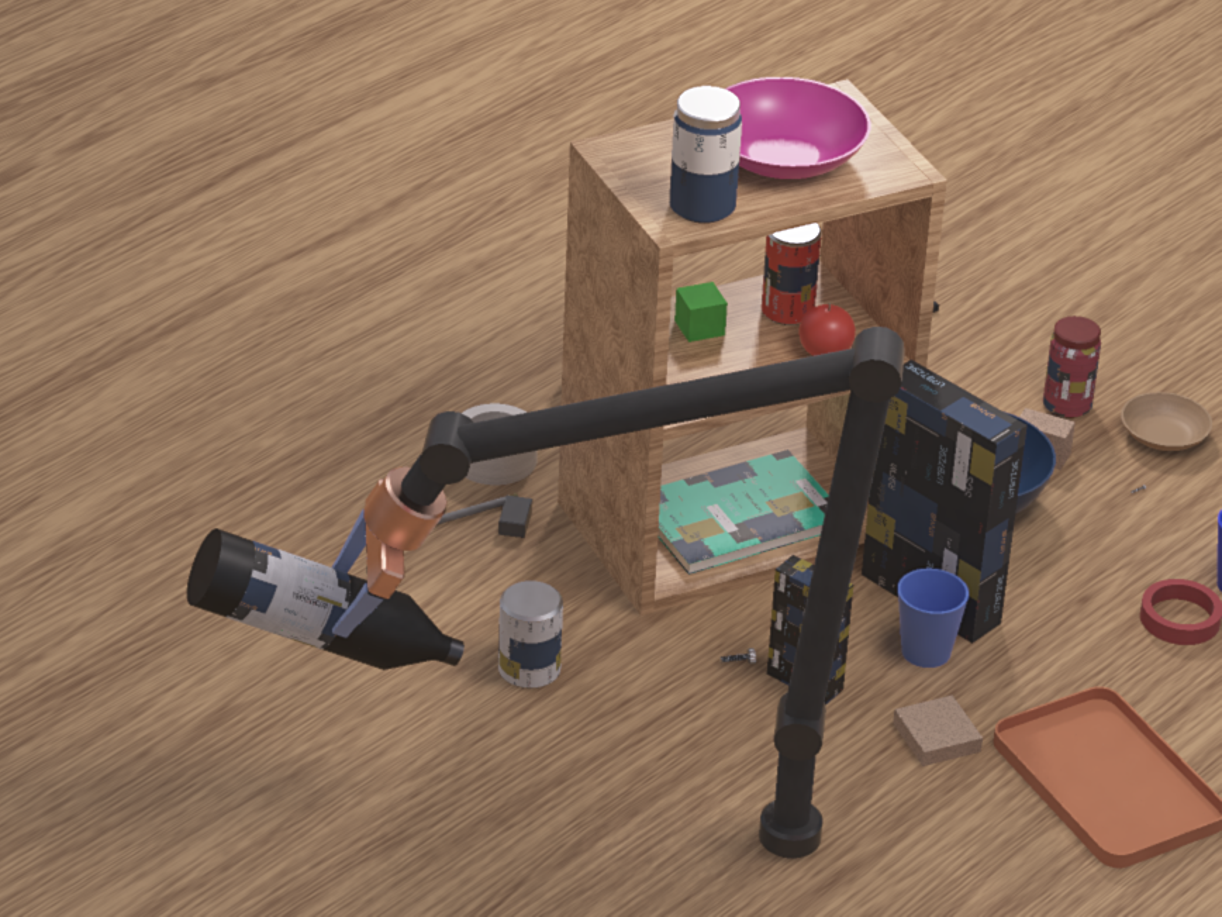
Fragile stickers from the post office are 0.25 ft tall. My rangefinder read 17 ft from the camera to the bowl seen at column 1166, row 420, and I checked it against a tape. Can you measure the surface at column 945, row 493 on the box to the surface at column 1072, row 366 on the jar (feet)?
1.7
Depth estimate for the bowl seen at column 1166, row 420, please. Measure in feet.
17
